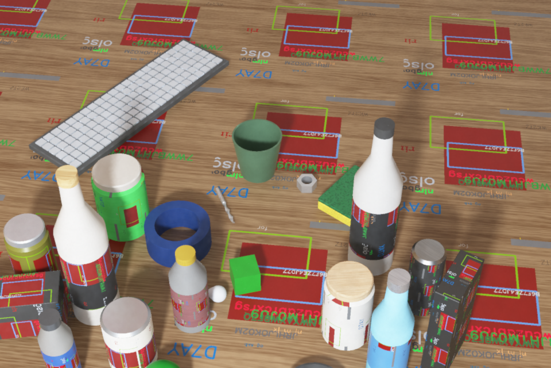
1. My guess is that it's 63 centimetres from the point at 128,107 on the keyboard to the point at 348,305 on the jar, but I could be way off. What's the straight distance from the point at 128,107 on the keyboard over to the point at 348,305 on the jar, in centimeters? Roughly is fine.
70
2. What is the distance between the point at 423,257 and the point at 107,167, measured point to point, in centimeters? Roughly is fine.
54
